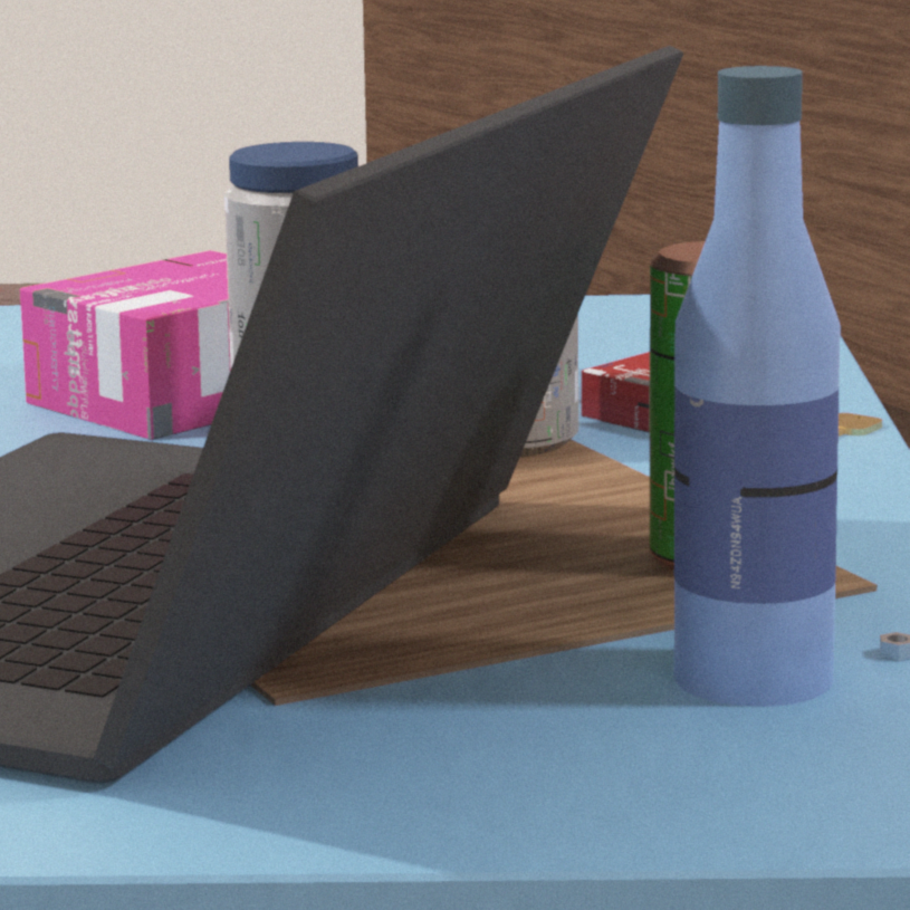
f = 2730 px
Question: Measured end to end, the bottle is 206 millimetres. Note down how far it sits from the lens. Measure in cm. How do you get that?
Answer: Real size = 20.6 cm (given)
Endpoints: (757, 66), (757, 706)
Apparent size = 706 - 66 = 640 px
Depth = focal length * real size / apparent size = 2730 * 20.6 / 640 = 87.9 cm
